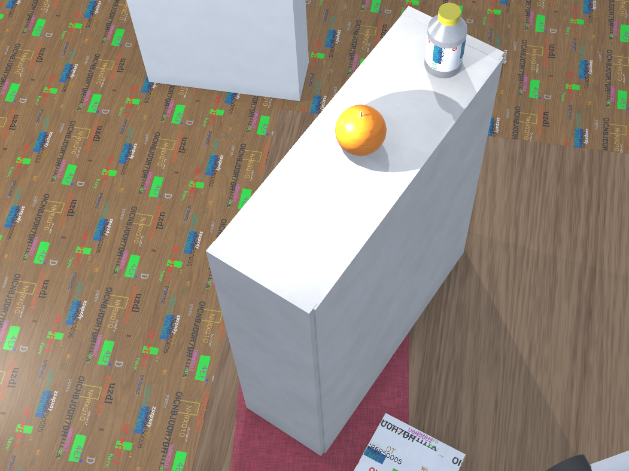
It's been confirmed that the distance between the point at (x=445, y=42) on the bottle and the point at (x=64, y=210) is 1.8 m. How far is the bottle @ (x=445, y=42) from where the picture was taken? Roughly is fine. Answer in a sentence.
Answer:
That's 1.3 m.
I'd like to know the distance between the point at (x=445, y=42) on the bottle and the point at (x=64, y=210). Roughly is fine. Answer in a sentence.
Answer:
No need to estimate: it's 1.8 m.
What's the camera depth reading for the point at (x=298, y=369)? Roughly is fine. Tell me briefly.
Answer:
1.4 m from the camera.
